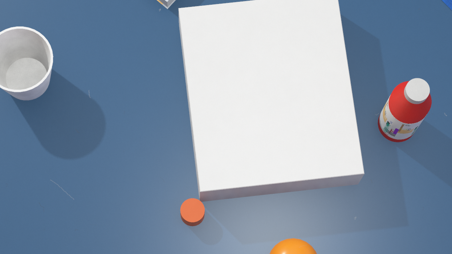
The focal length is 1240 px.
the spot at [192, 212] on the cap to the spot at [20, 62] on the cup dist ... 0.32 meters
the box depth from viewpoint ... 1.64 meters
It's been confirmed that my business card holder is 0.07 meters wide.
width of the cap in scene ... 0.03 meters
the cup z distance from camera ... 1.72 meters
